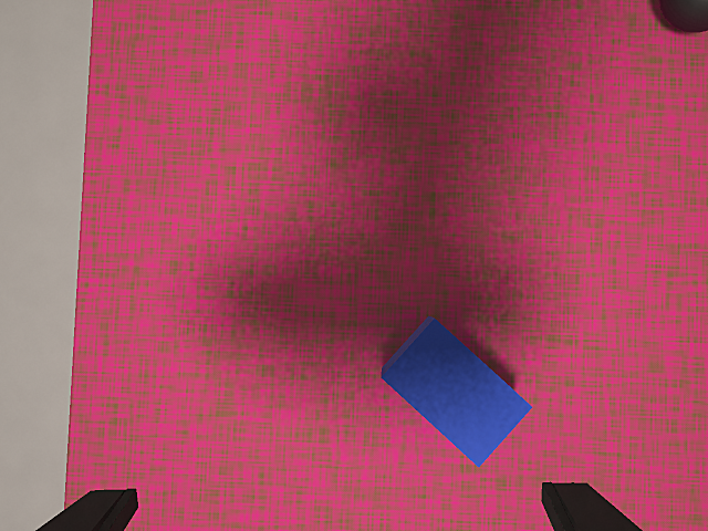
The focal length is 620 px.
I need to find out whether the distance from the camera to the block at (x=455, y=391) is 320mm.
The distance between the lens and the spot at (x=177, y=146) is 342mm.
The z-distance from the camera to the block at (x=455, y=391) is 285mm.
